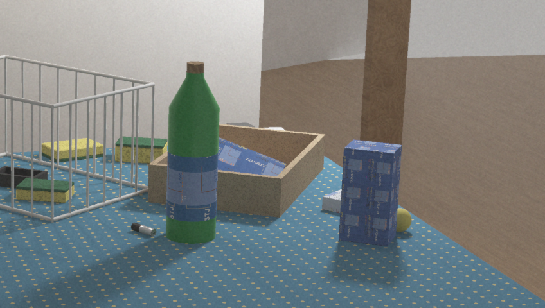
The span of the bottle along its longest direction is 0.32 m.
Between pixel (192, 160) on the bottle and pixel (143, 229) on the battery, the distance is 0.17 m.
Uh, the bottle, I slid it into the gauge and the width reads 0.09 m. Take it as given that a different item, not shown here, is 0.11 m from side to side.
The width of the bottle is 0.09 m.
